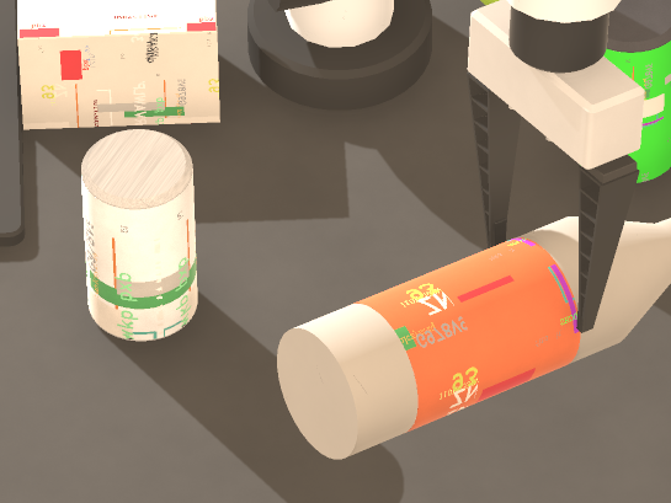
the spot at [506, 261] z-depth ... 3.5 m
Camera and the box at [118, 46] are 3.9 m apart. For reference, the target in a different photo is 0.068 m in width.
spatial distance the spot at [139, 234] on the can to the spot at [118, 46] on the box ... 0.2 m
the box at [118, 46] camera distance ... 3.9 m
